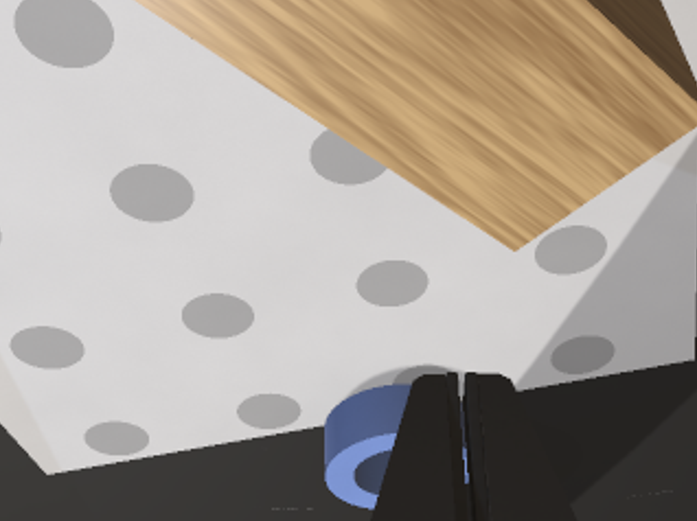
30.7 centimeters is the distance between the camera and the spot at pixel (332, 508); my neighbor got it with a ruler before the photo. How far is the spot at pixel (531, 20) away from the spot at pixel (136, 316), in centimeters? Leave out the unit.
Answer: 13.4
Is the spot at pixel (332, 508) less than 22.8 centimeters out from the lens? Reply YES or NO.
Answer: NO
